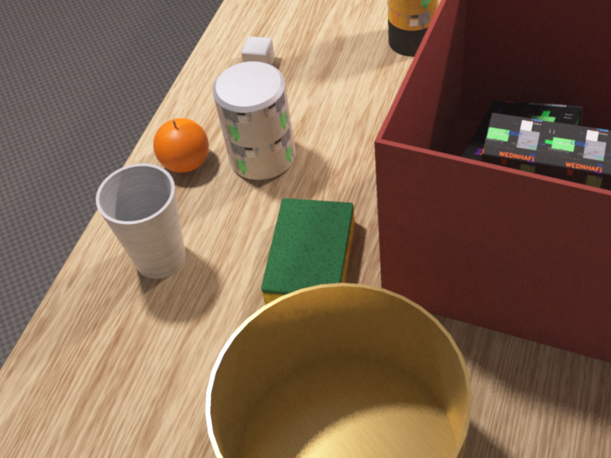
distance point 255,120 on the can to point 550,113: 30cm.
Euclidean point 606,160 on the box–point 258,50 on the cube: 46cm.
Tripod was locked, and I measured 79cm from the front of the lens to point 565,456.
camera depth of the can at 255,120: 95cm.
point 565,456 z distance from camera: 79cm.
